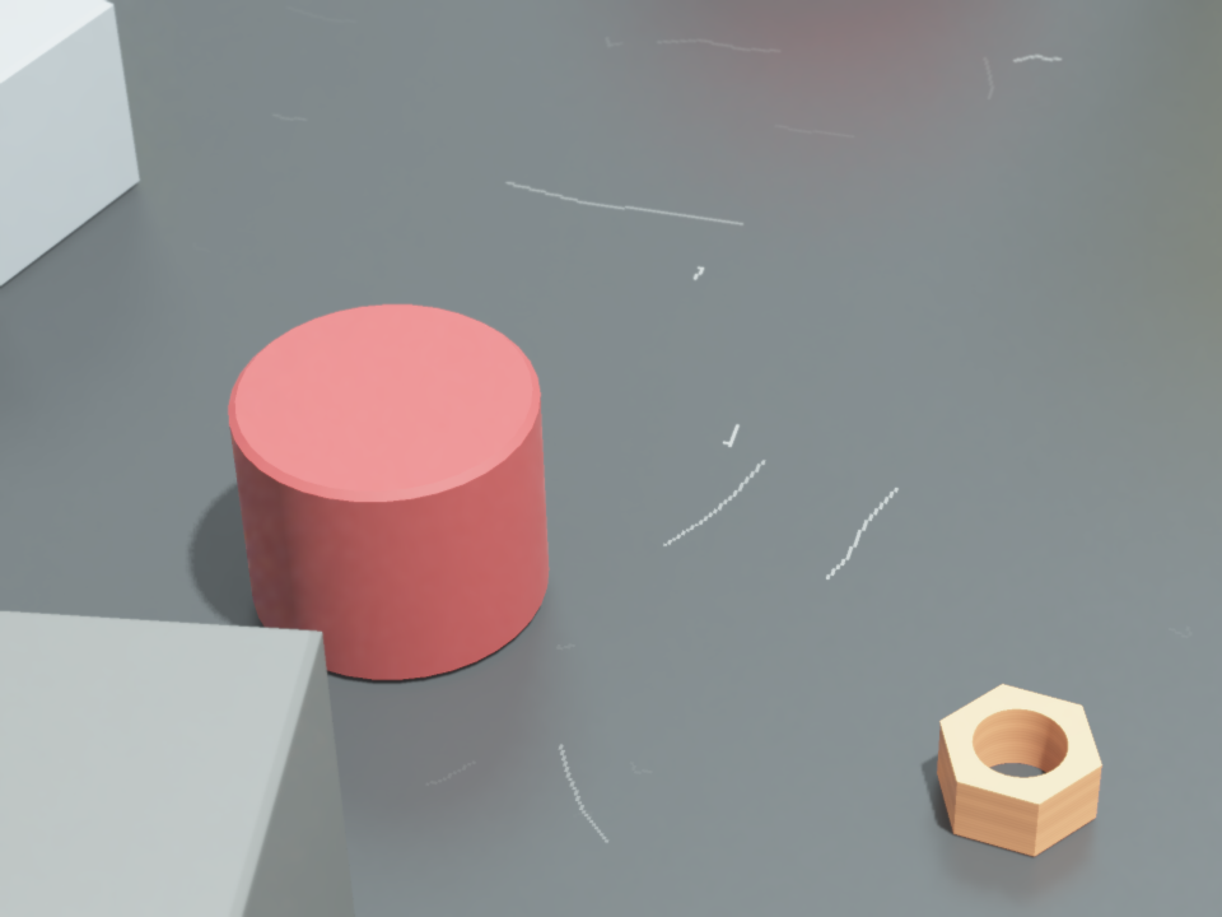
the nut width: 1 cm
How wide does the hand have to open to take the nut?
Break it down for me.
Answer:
Actual span: about 1.0 cm (from the question)
No estimate is needed, so the answer is 1.0 cm.
